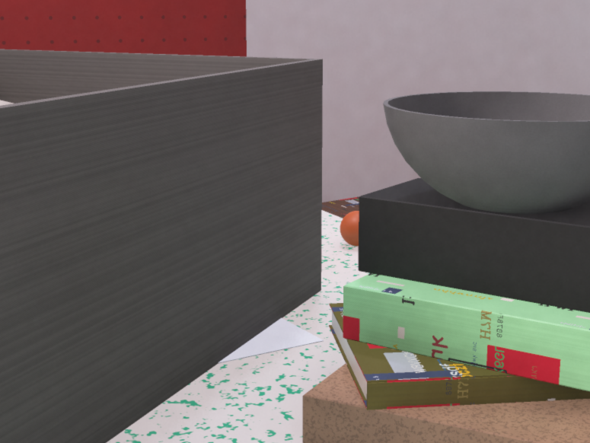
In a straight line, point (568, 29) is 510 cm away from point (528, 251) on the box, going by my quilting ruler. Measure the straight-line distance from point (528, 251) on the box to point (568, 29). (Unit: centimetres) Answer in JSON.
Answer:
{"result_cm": 510}
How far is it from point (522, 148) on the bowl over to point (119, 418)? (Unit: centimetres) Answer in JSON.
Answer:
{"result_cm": 30.4}
